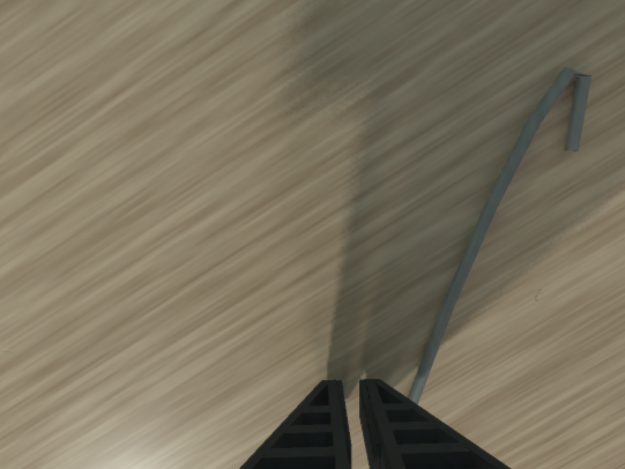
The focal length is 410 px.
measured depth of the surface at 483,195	100 mm.
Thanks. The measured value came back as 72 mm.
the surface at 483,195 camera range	72 mm.
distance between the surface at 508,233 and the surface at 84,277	75 mm.
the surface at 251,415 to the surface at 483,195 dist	59 mm.
